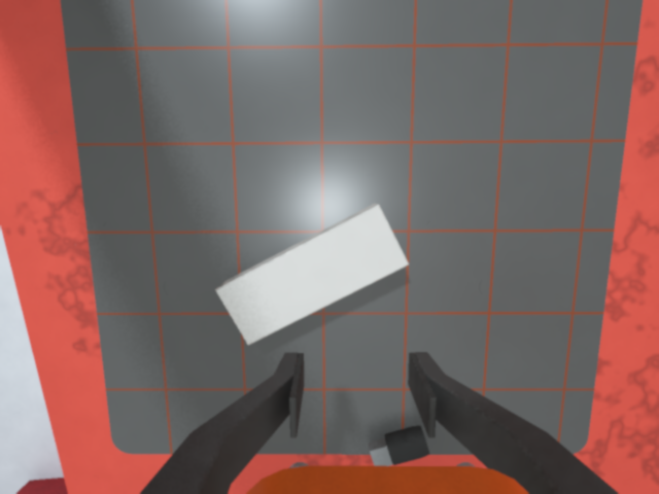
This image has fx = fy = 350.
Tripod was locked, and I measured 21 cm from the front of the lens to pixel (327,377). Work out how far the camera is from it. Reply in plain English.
21 cm from the camera.
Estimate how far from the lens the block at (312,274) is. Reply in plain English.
18 cm from the camera.
